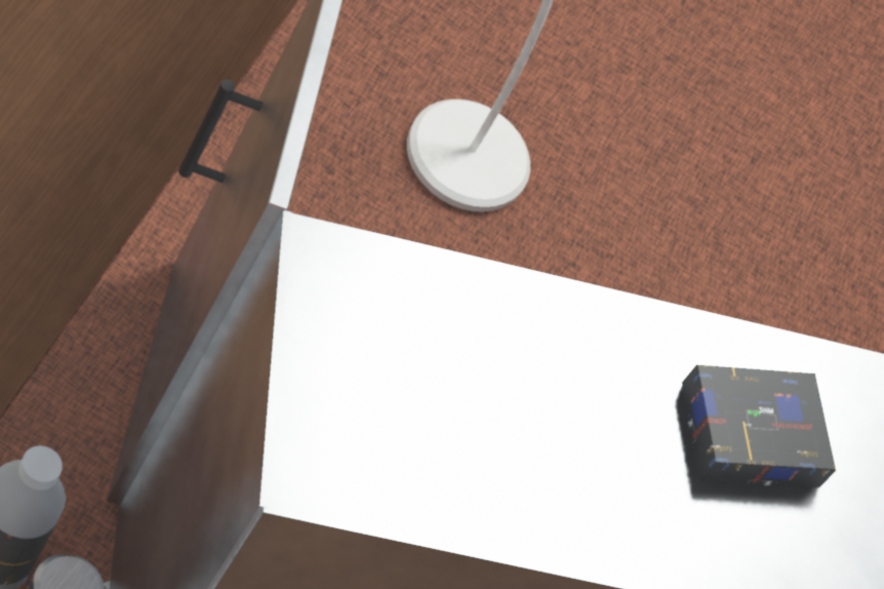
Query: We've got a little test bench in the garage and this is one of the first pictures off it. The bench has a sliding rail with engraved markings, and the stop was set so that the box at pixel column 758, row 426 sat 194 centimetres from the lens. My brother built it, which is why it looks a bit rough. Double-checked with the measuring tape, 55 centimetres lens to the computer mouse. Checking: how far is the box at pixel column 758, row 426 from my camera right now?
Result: 194 centimetres.
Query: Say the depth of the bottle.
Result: 212 centimetres.
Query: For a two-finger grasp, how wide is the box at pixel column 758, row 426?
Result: 9 centimetres.
